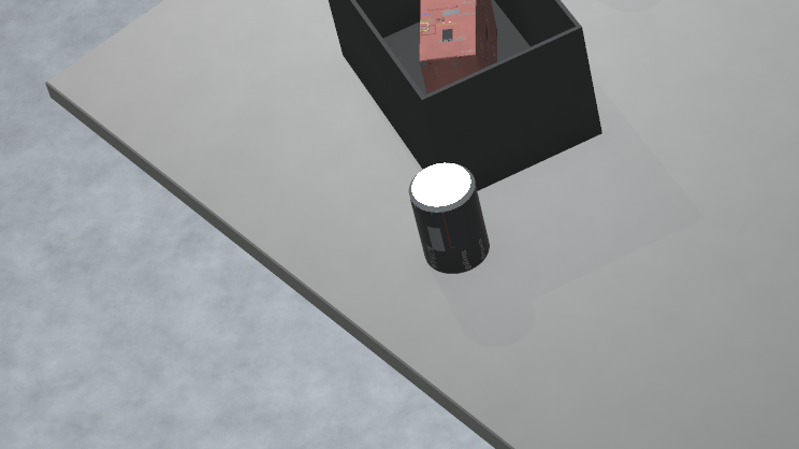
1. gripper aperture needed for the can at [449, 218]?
approximately 0.07 m
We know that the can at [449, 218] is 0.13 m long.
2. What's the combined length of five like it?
0.65 m
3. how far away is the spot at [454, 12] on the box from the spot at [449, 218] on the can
approximately 0.27 m
